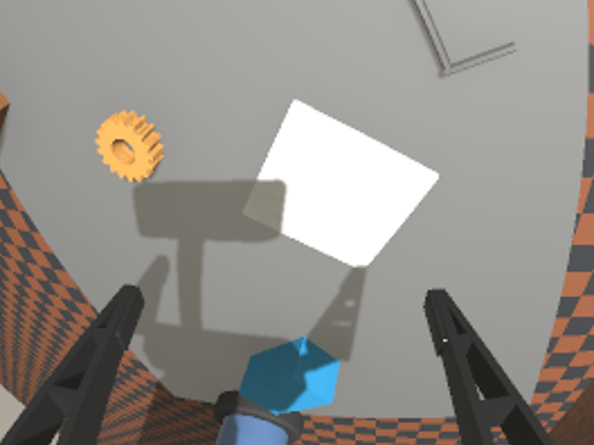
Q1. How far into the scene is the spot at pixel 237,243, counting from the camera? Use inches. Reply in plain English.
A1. The camera depth at the spot at pixel 237,243 is 9.1 in.

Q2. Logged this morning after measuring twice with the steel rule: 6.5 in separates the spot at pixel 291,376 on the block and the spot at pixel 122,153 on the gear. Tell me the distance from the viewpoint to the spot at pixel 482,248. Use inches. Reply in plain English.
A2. Measured from the camera, the spot at pixel 482,248 is 7.5 in away.

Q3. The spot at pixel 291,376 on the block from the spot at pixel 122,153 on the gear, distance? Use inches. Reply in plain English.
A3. The distance from the spot at pixel 291,376 on the block to the spot at pixel 122,153 on the gear is 6.5 in.

